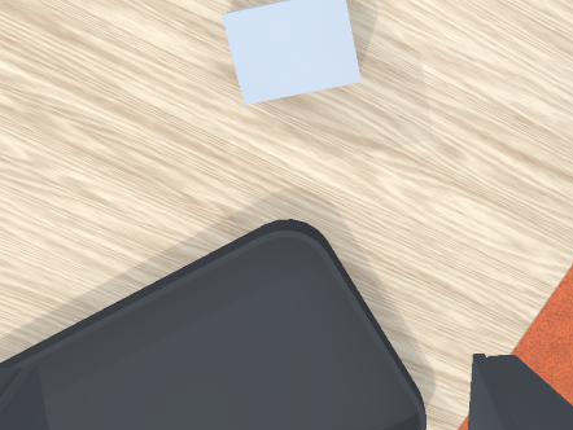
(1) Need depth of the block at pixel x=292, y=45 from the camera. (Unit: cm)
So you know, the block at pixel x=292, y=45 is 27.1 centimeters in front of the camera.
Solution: 27.1 centimeters
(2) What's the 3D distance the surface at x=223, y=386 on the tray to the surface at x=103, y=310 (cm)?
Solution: 8.1 centimeters
